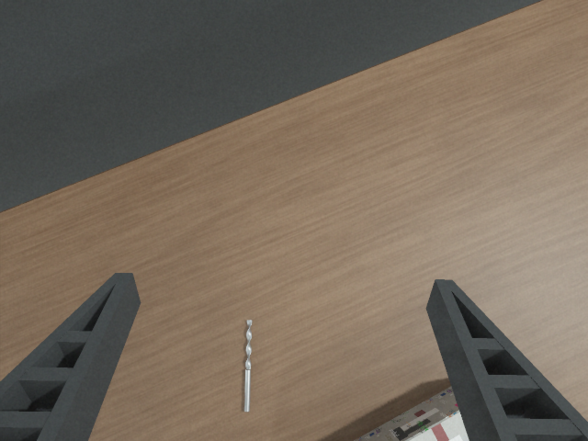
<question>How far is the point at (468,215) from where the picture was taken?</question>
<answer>11.8 inches</answer>
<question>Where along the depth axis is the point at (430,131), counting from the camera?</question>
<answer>12.4 inches</answer>
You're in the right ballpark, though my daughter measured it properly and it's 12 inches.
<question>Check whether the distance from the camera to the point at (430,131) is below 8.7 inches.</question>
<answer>no</answer>
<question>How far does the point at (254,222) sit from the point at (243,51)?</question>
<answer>12.2 inches</answer>
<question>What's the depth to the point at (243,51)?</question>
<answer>20.2 inches</answer>
